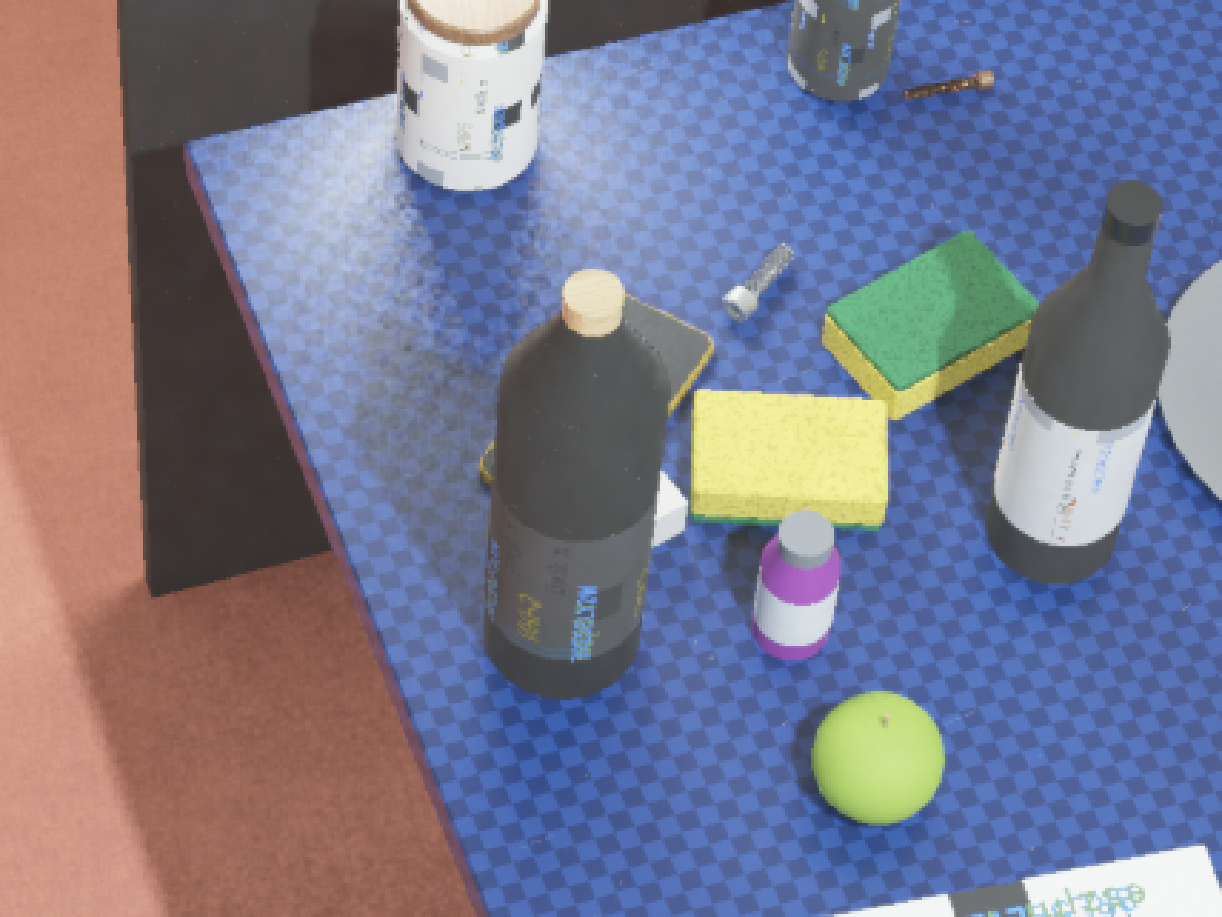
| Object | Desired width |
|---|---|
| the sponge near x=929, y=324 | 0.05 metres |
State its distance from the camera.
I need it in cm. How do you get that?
True size: about 7.7 cm
Opposite edges: (900, 269), (963, 380)
Size in pixels = sqrt((963 - 900)^2 + (380 - 269)^2) = 128 px
Focal length: about 4240 px
Distance from the camera = focal length * true size / size in pixels = 4240 * 7.7 / 128 = 255.1 cm
